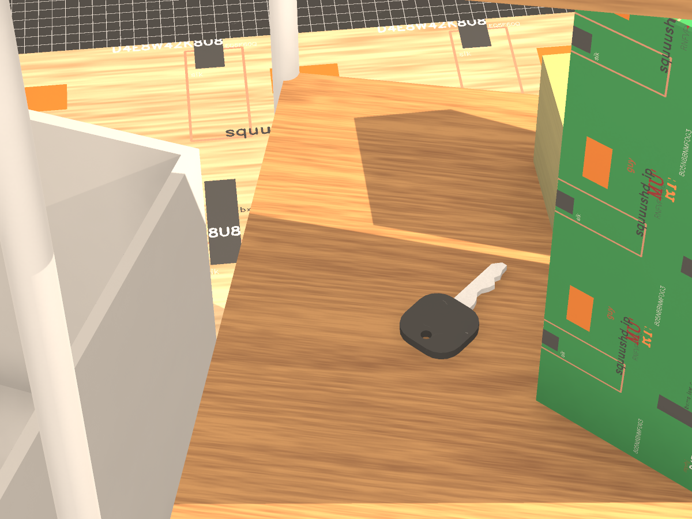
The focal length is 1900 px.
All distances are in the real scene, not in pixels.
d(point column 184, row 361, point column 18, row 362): 0.147 meters
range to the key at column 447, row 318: 0.68 meters
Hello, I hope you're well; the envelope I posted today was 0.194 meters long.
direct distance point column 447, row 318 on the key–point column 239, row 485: 0.101 meters
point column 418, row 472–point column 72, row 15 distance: 1.892 meters
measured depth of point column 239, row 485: 0.635 meters
